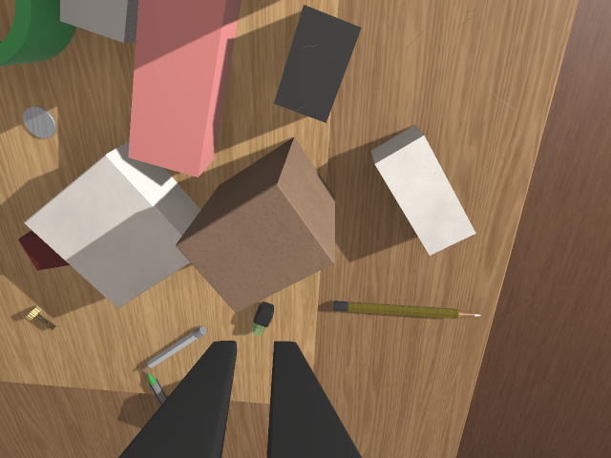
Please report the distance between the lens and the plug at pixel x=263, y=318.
0.363 metres
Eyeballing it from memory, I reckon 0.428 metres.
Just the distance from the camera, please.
0.363 metres
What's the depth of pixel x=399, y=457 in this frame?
0.47 metres
